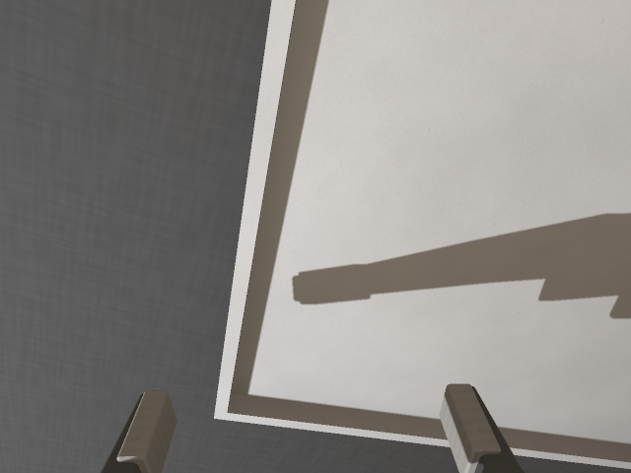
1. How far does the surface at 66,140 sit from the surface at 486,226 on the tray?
They're about 14.3 centimetres apart.
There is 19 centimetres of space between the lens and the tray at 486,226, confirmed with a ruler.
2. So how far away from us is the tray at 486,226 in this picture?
Using the given value, 19 centimetres.
